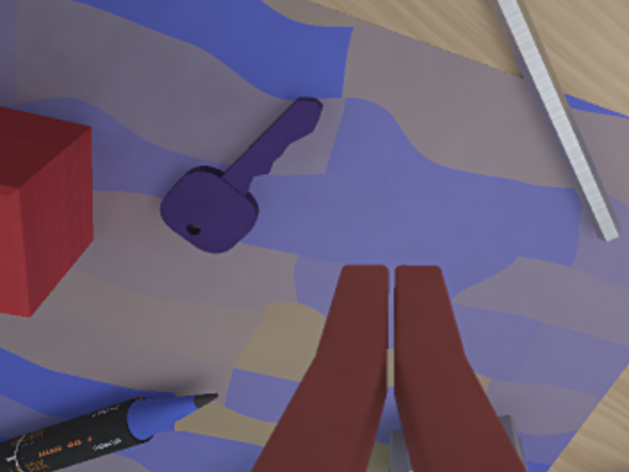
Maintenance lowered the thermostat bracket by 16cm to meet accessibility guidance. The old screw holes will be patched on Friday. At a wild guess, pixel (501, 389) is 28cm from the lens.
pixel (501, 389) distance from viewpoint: 19cm
